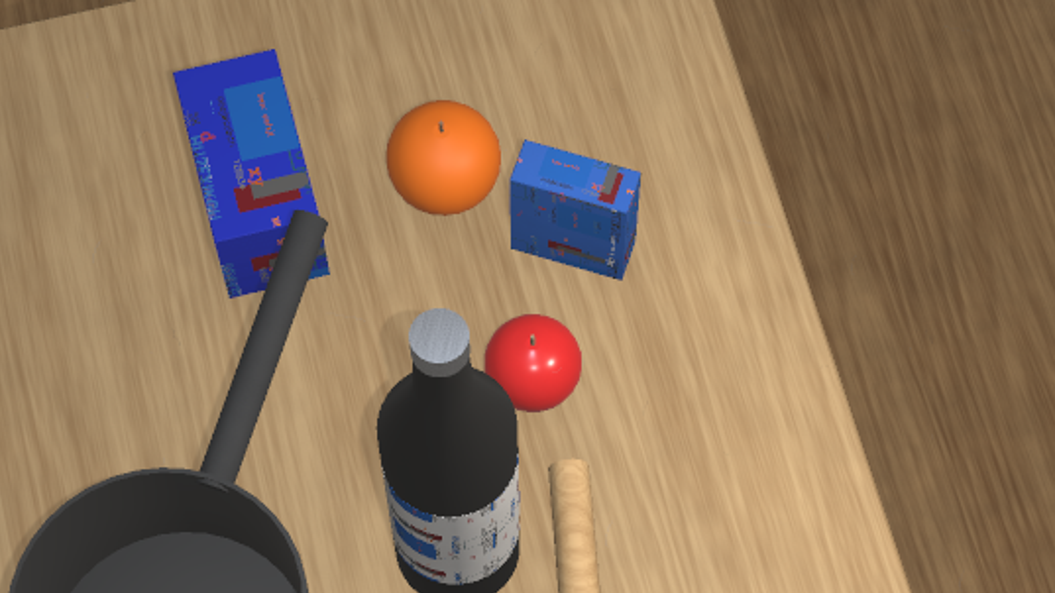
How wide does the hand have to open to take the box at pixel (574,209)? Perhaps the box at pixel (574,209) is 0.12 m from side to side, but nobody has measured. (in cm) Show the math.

Depth ~ 145.5 cm
Edge pixels: (510, 192), (635, 227)
Apparent span = sqrt((635 - 510)**2 + (227 - 192)**2) = 130 px
Focal length ~ 2380 px
Actual span = depth * apparent span / focal length = 145.5 * 130 / 2380 = 7.9 cm
